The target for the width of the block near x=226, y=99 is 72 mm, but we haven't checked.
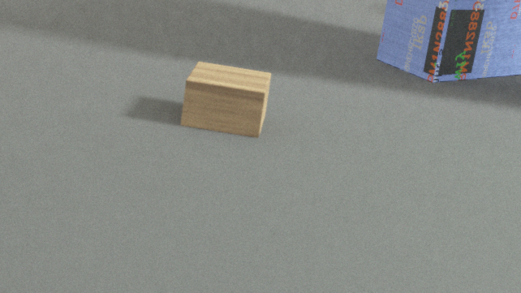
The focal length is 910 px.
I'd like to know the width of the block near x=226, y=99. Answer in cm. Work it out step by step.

Distance from the camera ≈ 36.2 cm
Endpoints: (184, 92), (265, 105)
Apparent span = sqrt((265 - 184)^2 + (105 - 92)^2) = 82 px
Physical span = distance from the camera * apparent span / focal length = 36.2 * 82 / 910 = 3.3 cm
